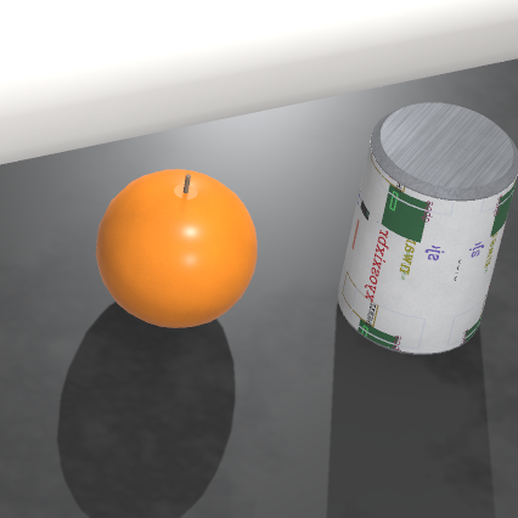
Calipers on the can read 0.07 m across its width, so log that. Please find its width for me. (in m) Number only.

0.07

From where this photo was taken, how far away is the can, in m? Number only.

1.3

